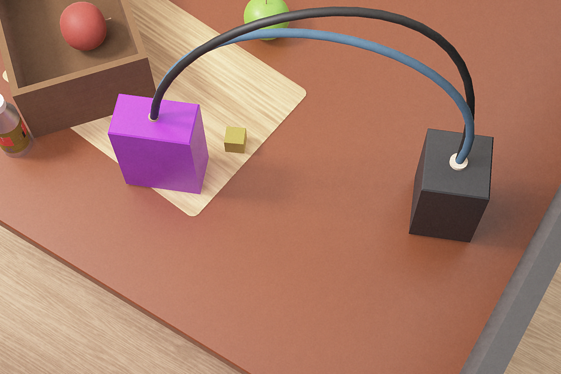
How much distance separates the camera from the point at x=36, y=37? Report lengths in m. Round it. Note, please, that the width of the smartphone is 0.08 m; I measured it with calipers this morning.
1.5 m
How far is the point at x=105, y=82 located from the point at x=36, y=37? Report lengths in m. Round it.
0.2 m
